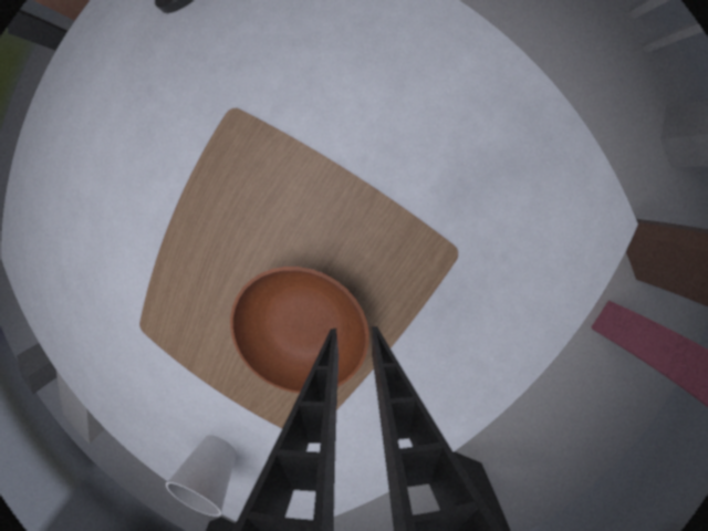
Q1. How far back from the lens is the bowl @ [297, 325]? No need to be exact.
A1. approx. 0.25 metres

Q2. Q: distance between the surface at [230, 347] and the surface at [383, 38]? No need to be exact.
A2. approx. 0.38 metres

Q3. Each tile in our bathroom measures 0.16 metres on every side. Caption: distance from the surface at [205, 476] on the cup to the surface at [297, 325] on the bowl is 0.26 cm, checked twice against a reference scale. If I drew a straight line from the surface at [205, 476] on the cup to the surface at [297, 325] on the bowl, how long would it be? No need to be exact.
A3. That 0.26 cm doesn't fit this picture. I'd estimate 0.26 metres.

